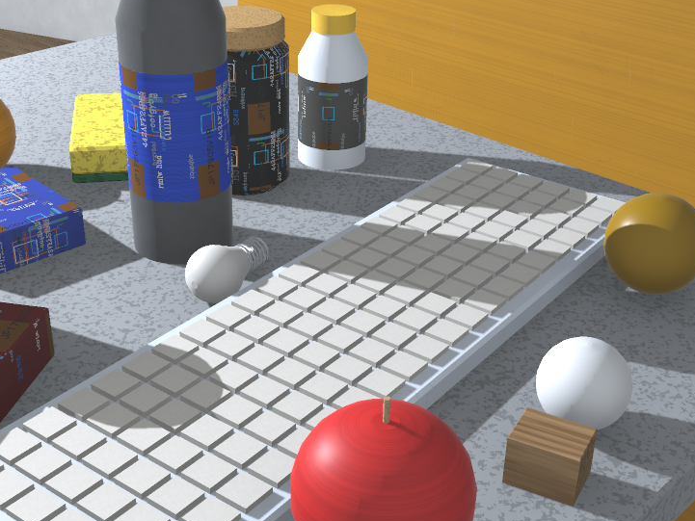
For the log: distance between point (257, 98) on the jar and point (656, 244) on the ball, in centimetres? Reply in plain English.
The straight-line distance between point (257, 98) on the jar and point (656, 244) on the ball is 26 cm.

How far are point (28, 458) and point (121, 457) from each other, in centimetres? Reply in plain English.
A string stretched from point (28, 458) to point (121, 457) would measure 4 cm.

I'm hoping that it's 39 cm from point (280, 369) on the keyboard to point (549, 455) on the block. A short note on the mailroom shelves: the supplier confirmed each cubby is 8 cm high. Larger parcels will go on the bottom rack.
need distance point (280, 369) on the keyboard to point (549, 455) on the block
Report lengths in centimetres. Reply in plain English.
Taking depth into account, point (280, 369) on the keyboard and point (549, 455) on the block are 13 cm apart.

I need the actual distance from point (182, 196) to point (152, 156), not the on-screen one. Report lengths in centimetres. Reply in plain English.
The distance from point (182, 196) to point (152, 156) is 3 cm.

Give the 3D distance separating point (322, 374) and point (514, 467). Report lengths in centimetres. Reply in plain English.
Between point (322, 374) and point (514, 467), the distance is 10 cm.

